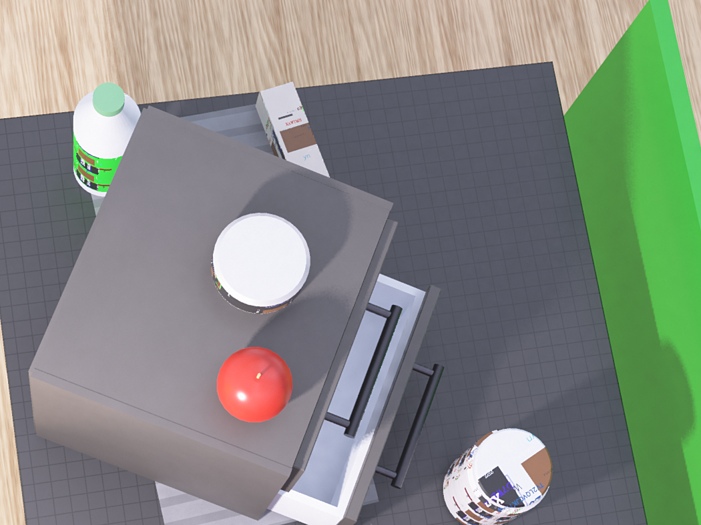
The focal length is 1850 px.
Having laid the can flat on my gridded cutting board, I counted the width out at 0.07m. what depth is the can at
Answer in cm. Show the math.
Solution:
Real size ≈ 7.0 cm (your figure)
Opposite edges: (215, 245), (305, 281)
Size in the image = √((305 − 215)² + (281 − 245)²) = 97 px
Distance from the camera = focal length × real size ÷ size in the image = 1850 × 7.0 ÷ 97 = 133.5 cm
